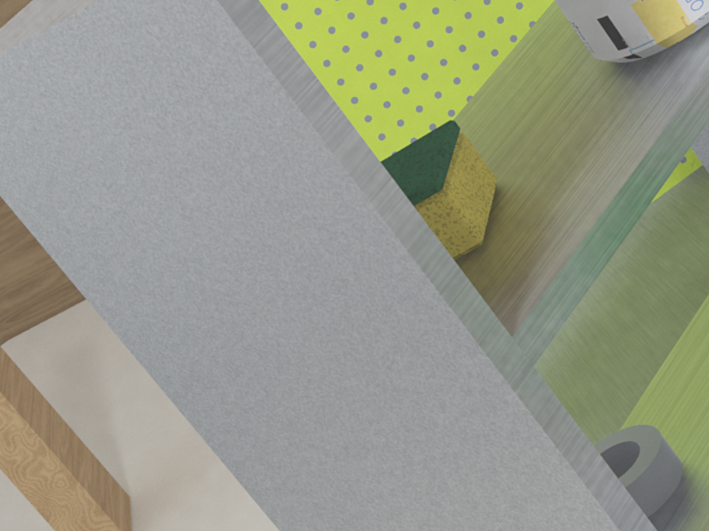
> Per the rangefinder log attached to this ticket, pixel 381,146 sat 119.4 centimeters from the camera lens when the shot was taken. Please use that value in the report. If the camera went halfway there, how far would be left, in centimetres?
That would be 59.7 centimeters.
